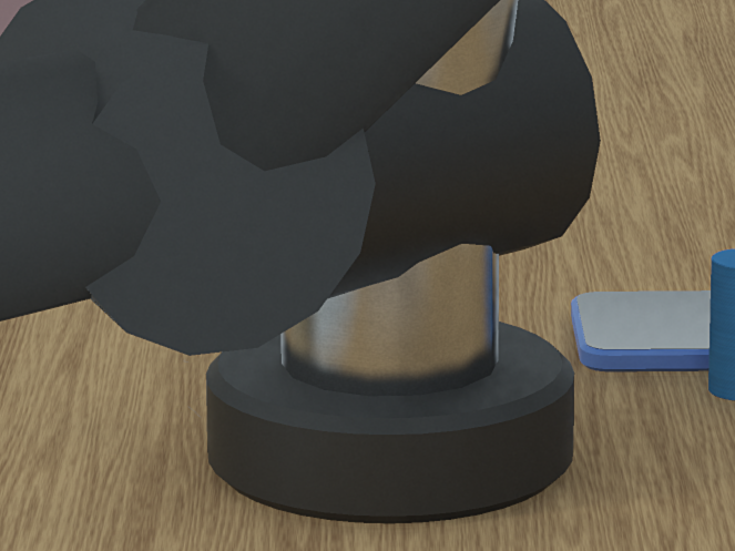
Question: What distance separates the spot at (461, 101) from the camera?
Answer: 1149mm

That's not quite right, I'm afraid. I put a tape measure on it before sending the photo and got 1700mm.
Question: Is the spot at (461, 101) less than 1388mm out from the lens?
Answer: no

